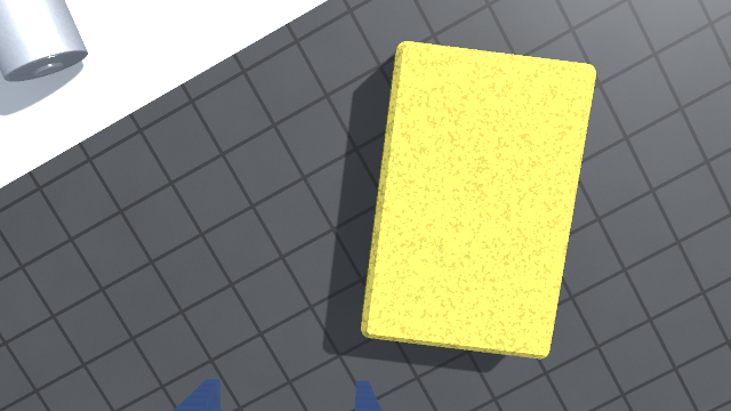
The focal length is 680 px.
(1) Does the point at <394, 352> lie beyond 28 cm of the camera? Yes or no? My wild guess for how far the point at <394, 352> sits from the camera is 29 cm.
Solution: No.
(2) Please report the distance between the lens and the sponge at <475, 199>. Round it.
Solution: 21 cm.
